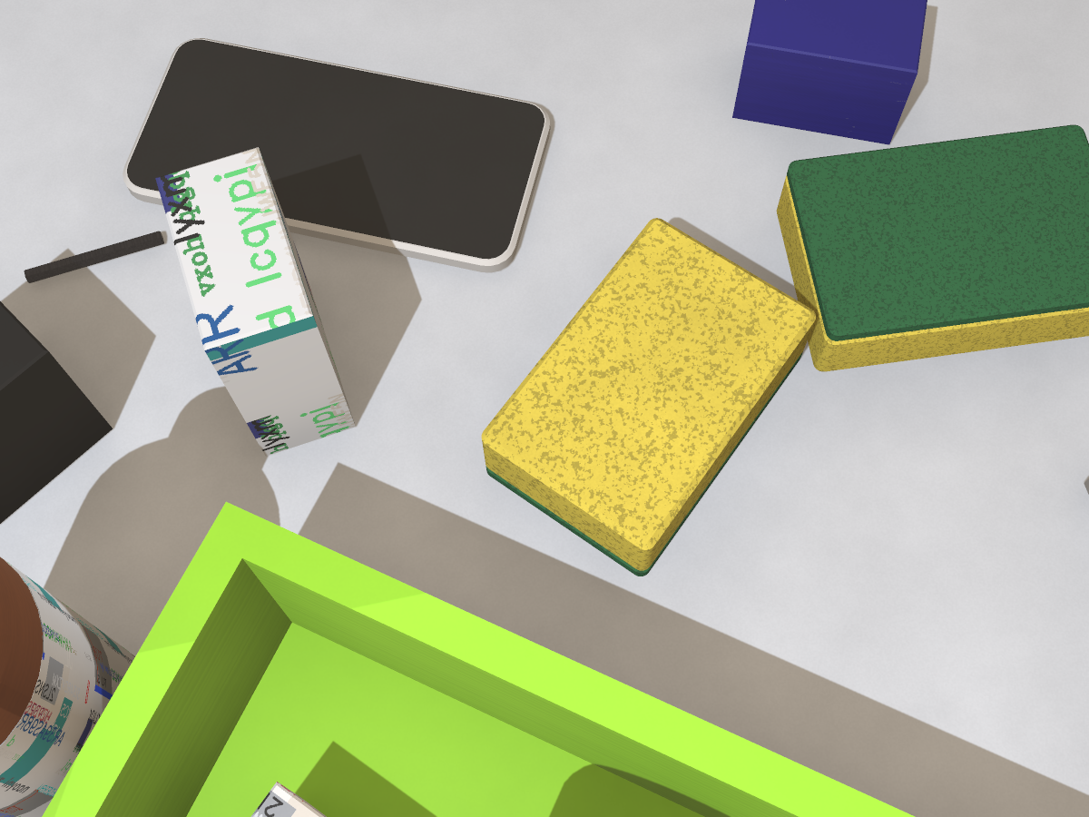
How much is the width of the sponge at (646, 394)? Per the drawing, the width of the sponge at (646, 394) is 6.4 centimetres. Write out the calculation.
True span: about 6.4 cm (as stated)
Answer: 6.4 cm
